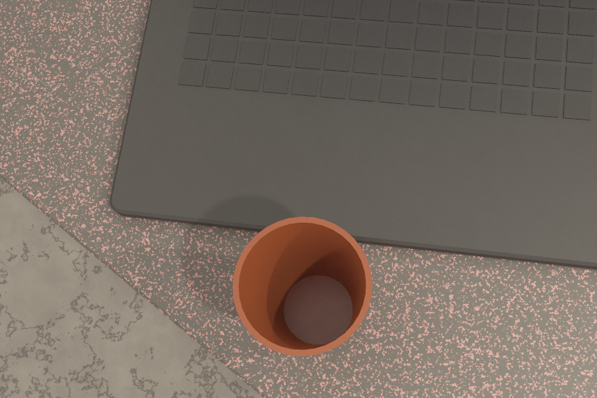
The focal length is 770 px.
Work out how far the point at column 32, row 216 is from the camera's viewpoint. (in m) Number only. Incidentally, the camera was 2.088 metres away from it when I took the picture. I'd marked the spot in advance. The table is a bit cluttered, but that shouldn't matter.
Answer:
2.088
